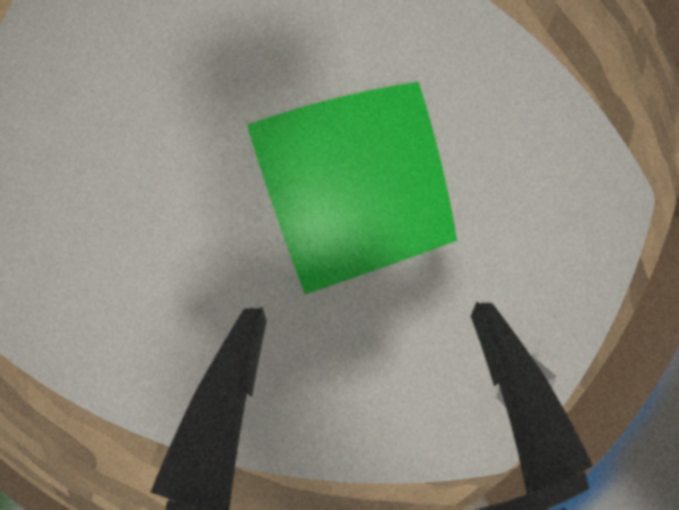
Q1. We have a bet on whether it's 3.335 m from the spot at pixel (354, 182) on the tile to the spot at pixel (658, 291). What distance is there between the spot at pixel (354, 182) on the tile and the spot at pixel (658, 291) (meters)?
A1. The distance is about 2.564 m.

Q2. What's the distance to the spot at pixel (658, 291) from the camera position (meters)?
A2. Close to 1.235 m.

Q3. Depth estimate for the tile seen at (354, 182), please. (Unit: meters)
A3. It's 0.129 m away.

